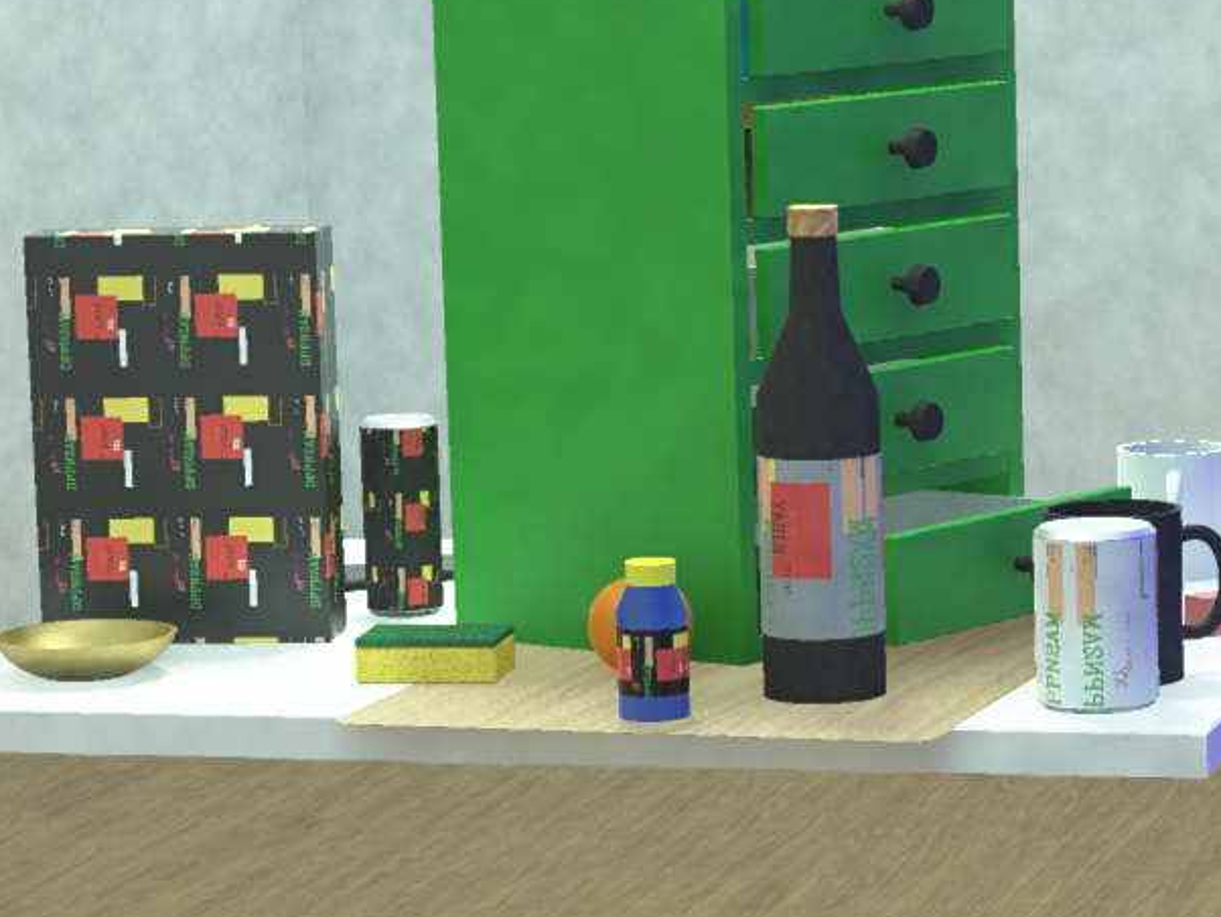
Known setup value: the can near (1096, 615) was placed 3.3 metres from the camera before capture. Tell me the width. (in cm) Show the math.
Depth = 330.0 cm (your figure)
Opposite edges: (1035, 616), (1156, 614)
Apparent size = √((1156 − 1035)² + (616 − 614)²) = 121 px
Focal length ≈ 5500 px
Physical size = depth × apparent size ÷ focal length = 330.0 × 121 ÷ 5500 = 7.3 cm
